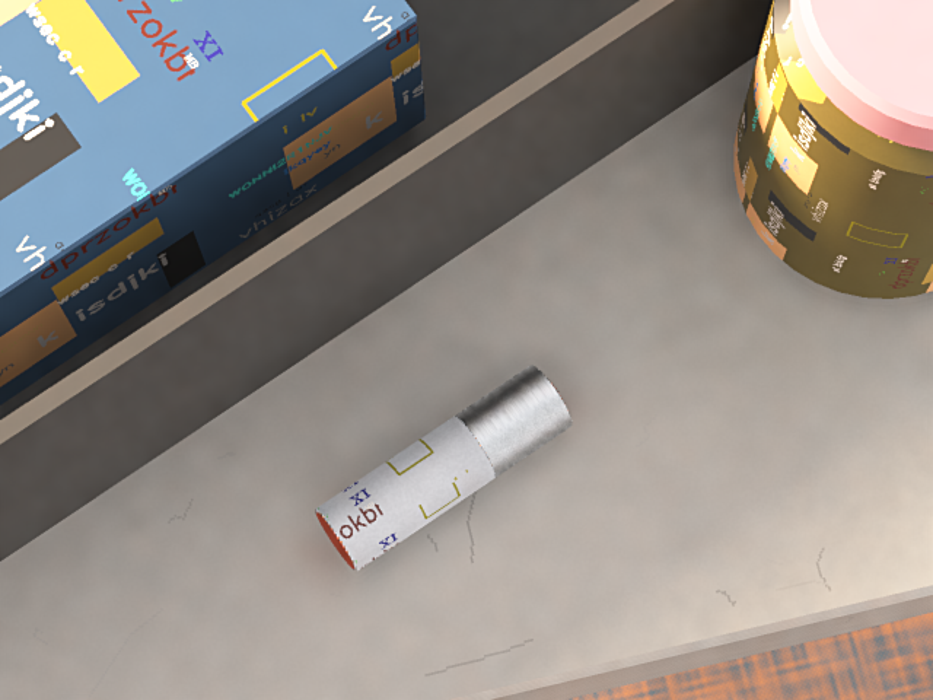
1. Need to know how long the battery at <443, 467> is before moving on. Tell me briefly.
Roughly 6.6 cm.
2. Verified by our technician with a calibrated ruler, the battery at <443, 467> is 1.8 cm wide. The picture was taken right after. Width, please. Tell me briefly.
1.8 cm wide.
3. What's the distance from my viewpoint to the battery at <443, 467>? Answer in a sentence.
It's 61.4 cm away.
